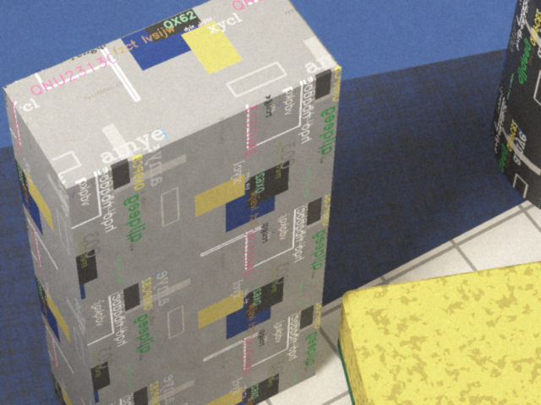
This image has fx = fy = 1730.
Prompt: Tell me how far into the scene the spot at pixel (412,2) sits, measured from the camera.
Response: 68.8 inches

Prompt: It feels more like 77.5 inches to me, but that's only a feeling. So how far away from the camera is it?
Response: 68.8 inches

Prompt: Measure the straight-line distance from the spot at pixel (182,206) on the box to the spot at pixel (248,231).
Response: 1.5 inches

